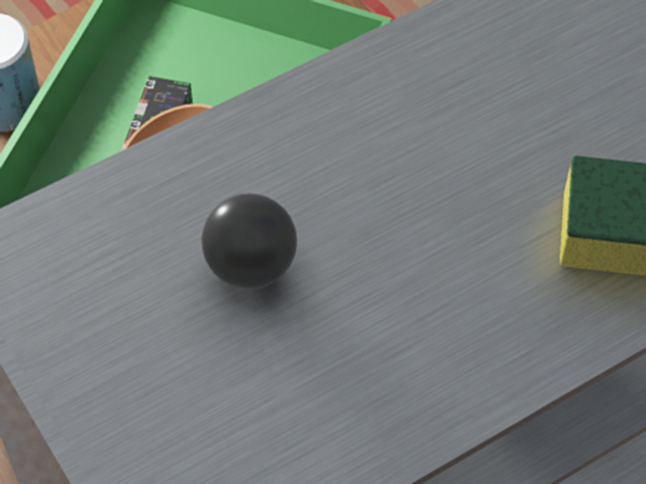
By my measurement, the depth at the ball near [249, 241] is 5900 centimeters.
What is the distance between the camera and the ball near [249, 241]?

I think there's been a mix-up: it looks like 93 centimeters, not 5900 centimeters.

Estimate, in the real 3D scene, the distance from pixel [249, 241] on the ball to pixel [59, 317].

13 centimeters

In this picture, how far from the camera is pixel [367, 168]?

102 centimeters

